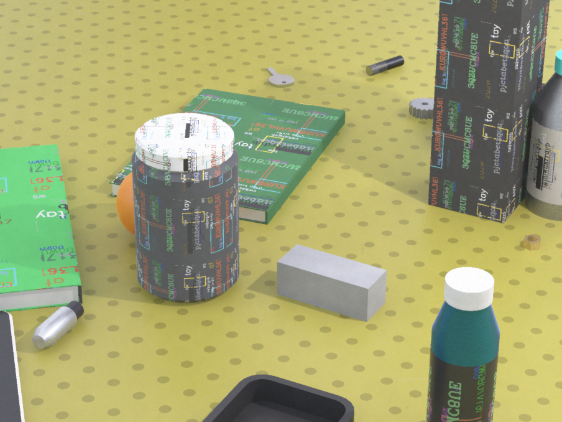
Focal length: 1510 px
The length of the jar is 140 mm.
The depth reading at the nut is 1198 mm.
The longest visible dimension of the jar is 140 mm.
